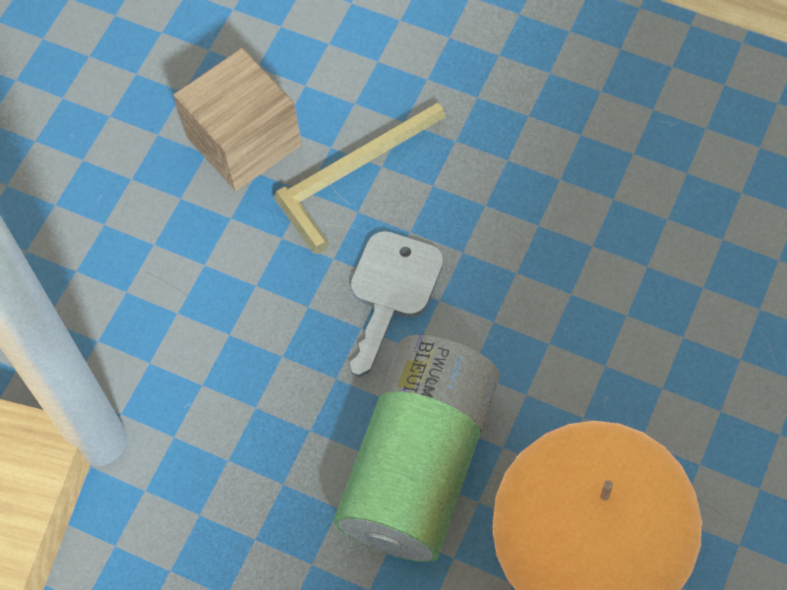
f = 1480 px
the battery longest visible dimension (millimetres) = 66
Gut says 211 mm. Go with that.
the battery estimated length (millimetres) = 66
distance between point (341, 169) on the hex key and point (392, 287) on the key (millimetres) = 47
